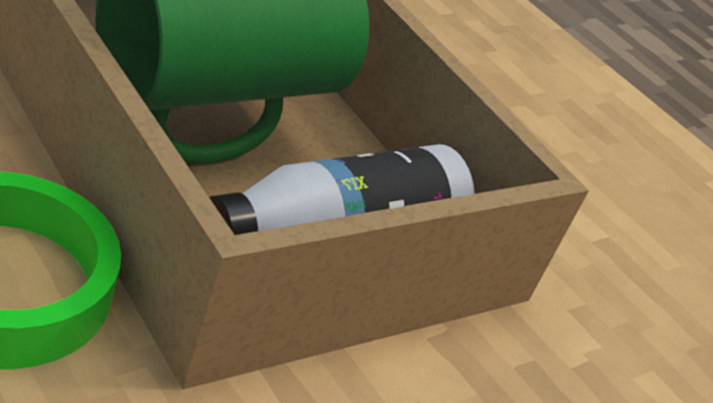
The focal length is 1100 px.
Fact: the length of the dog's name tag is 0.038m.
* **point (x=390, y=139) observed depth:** 0.63m
